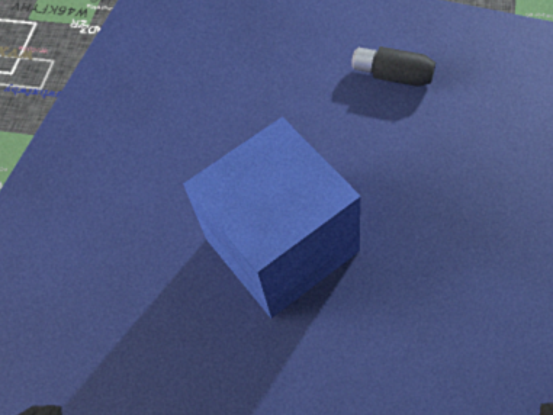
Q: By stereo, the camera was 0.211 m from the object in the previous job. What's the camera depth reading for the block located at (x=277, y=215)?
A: It's roughly 0.305 m from the lens.
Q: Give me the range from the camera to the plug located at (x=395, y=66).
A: I'd estimate 0.391 m.
